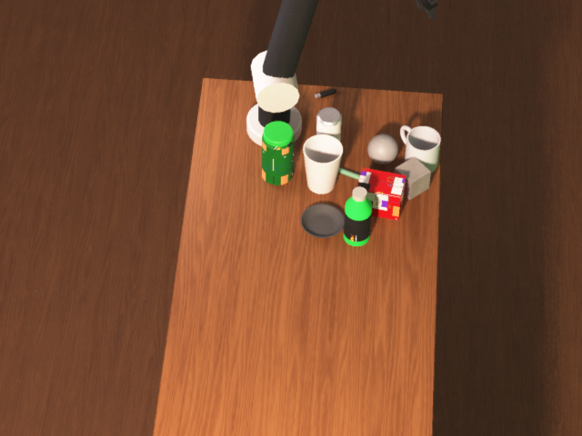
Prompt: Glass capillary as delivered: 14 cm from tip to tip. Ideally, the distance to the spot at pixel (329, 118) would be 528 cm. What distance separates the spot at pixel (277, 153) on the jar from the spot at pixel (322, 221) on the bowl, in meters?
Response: 0.17

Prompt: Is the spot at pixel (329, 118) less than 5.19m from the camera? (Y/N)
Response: Y

